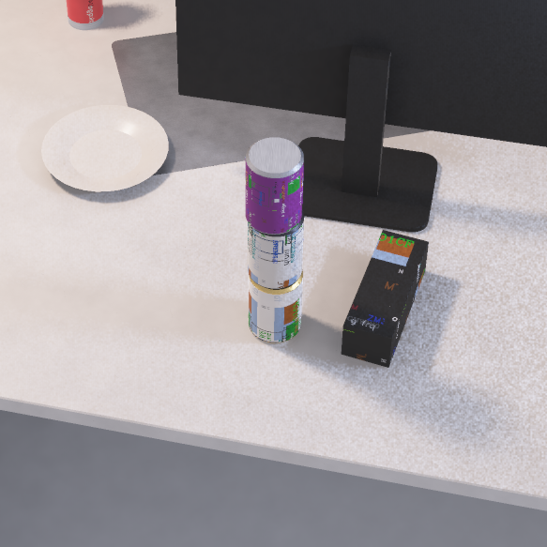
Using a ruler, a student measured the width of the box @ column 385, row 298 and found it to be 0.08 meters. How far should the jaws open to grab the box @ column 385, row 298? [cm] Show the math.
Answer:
Physical size = 8.0 cm (as stated)
There's nothing to calculate: the width is 8.0 cm.
